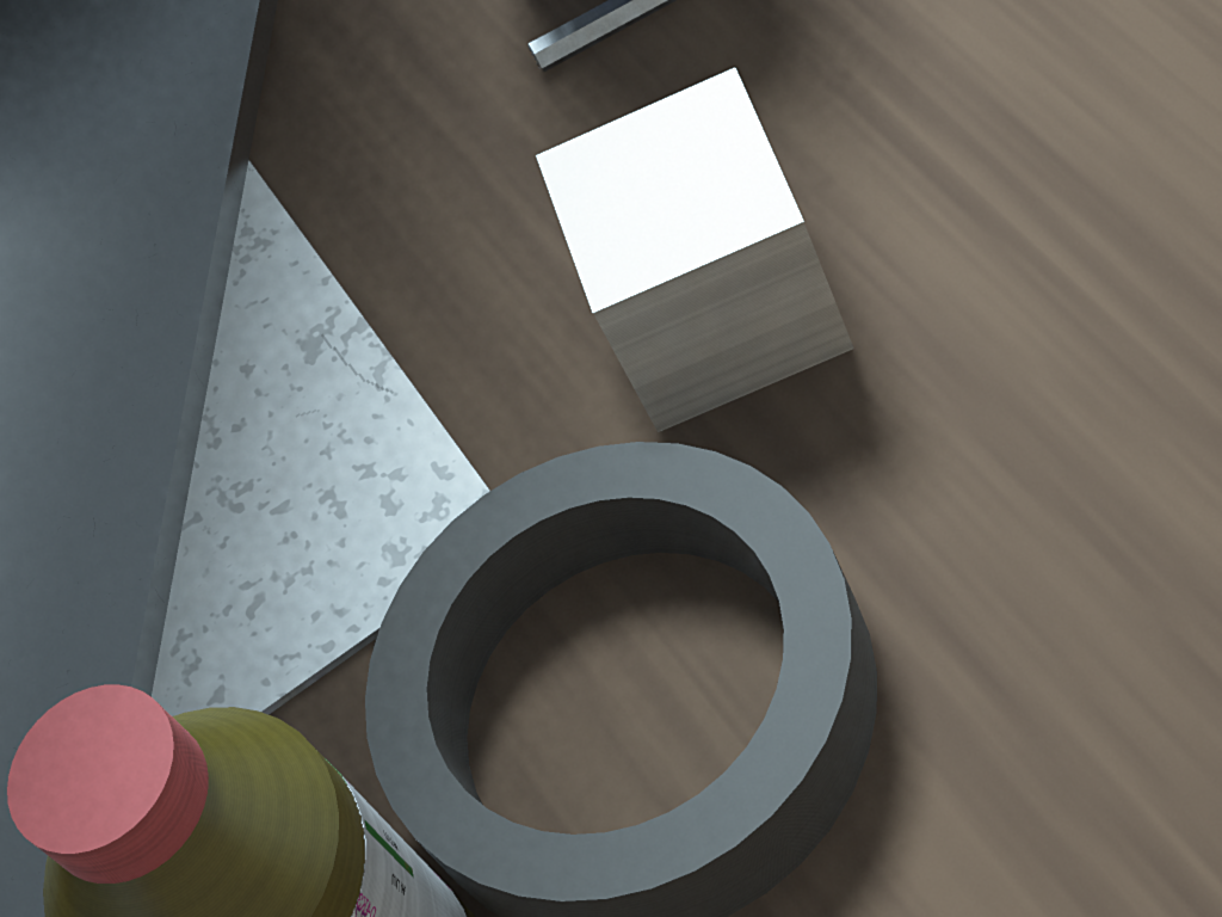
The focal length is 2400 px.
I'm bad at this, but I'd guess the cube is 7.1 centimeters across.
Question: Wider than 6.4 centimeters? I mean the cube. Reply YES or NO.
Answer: NO.

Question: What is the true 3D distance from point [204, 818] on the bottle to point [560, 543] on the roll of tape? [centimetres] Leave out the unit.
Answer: 13.9

